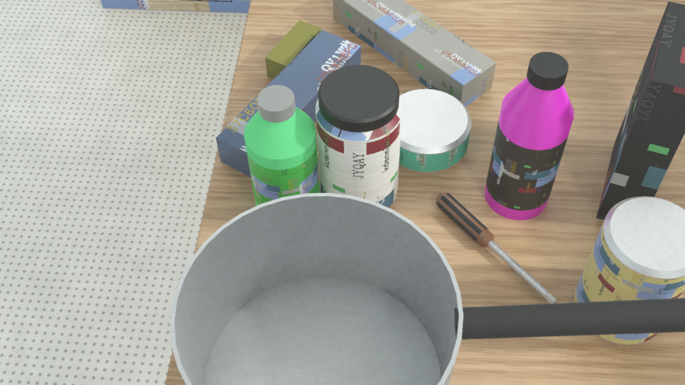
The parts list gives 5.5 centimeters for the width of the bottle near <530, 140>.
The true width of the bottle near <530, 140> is 5.5 centimeters.
